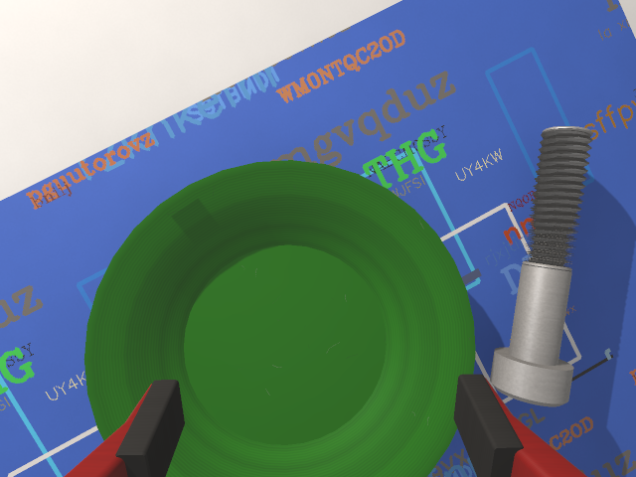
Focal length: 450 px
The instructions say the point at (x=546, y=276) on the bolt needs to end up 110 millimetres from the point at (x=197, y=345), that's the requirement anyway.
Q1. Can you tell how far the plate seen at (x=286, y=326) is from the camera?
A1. 194 millimetres

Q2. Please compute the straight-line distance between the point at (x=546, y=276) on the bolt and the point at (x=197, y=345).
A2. 147 millimetres

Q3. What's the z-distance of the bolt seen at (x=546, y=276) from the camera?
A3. 184 millimetres

